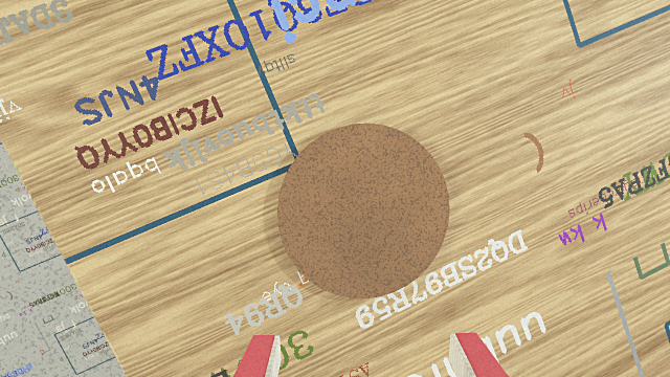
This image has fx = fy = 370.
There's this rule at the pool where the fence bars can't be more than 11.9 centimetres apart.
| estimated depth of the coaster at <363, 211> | 20.3 centimetres |
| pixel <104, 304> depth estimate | 18.9 centimetres |
